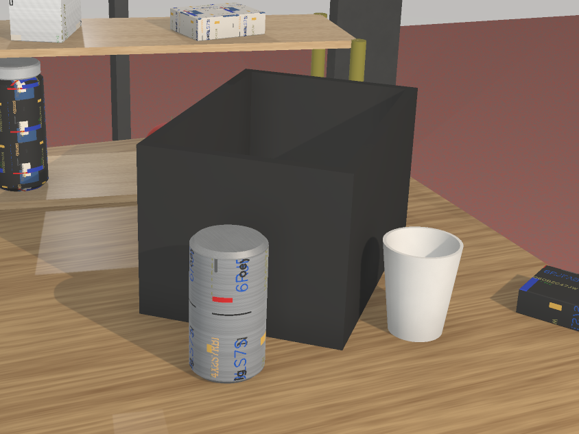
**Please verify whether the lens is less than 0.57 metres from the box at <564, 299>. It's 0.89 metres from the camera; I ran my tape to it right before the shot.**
No

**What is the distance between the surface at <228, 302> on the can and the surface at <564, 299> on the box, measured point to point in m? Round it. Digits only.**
0.31

